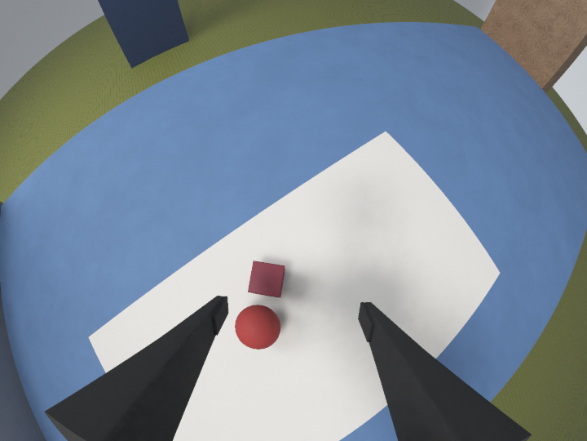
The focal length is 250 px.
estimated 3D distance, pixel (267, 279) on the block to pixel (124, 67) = 2.144 m.
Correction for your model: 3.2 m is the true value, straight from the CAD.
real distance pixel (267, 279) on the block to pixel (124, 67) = 3.2 m.
